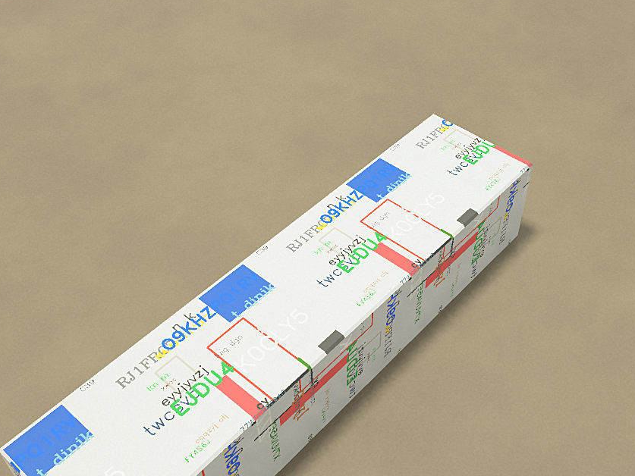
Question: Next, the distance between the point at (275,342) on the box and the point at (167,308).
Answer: 7.2 cm

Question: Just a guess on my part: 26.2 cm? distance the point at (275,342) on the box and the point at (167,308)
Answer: 7.2 cm

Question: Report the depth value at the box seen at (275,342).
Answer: 23.1 cm

